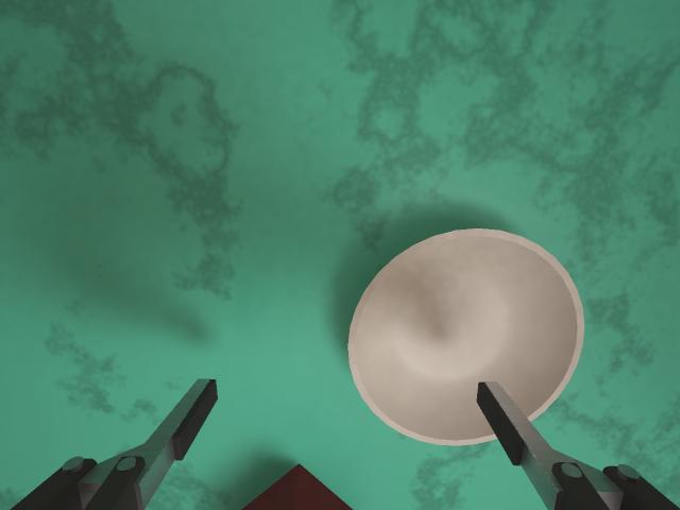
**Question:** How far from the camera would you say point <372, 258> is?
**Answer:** About 15.3cm.

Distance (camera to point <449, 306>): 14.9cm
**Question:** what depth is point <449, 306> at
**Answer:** 14.9cm.

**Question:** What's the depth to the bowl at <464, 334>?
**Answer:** About 15.2cm.

